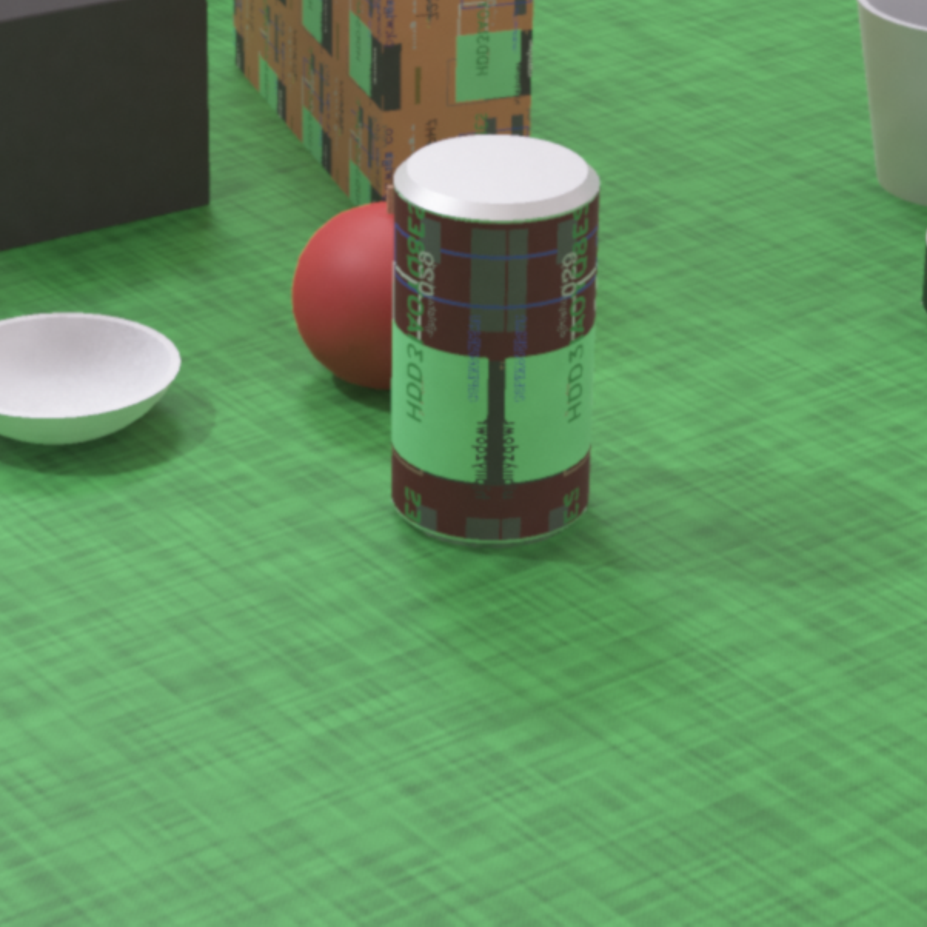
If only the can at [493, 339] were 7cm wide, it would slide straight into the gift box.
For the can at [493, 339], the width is 6cm.
